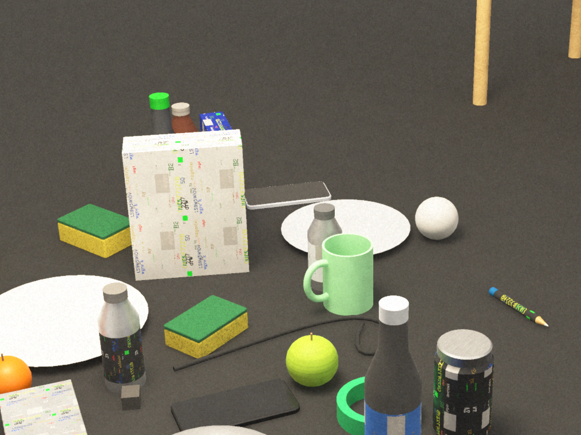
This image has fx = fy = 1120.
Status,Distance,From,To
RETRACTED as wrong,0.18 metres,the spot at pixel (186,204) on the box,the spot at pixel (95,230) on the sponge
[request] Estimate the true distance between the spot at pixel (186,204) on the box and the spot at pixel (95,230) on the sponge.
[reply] 0.19 metres.
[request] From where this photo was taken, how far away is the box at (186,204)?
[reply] 1.62 metres.
